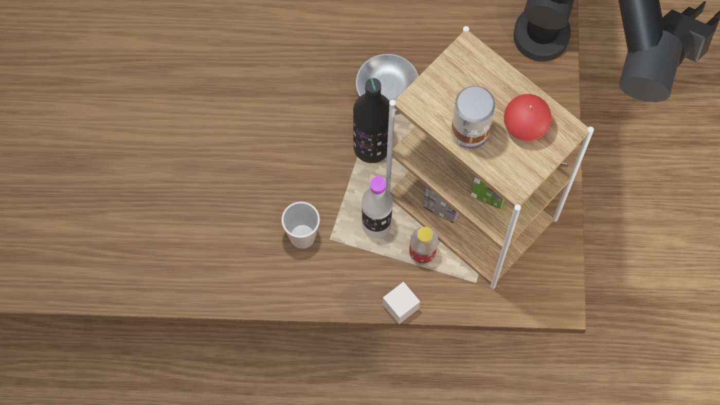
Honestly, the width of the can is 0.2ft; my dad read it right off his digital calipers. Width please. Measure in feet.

0.2ft

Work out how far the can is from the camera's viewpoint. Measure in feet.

7.2ft

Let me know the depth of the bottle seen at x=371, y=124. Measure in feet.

8.5ft

